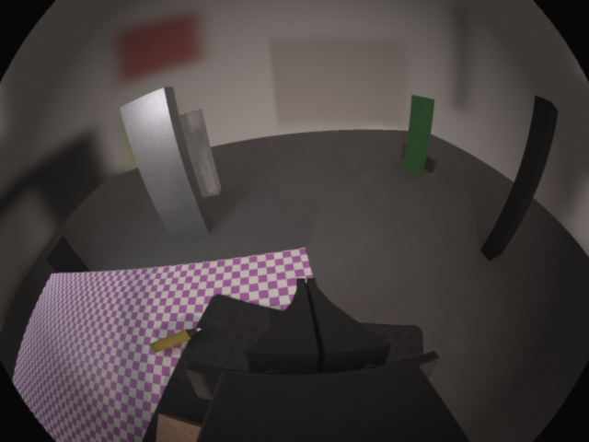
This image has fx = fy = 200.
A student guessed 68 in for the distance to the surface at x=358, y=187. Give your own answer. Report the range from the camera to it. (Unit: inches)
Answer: ~81.8 in
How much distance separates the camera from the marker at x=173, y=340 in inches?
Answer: ~9.9 in
